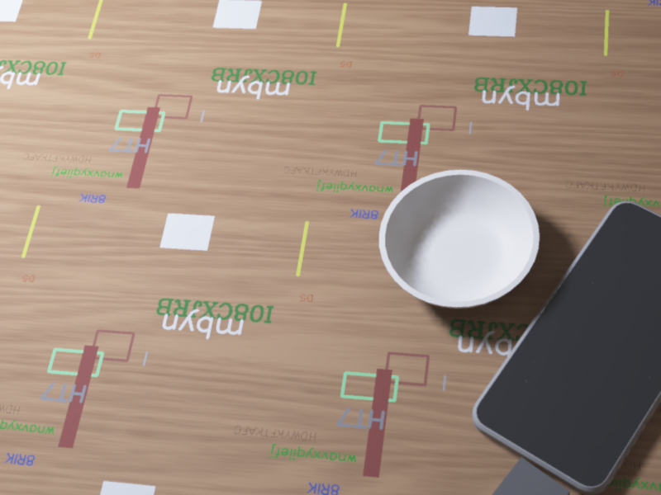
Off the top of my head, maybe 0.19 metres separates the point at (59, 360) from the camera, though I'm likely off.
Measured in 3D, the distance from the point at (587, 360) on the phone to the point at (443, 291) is 0.08 metres.
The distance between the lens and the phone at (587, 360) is 0.59 metres.
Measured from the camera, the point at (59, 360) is 0.63 metres away.
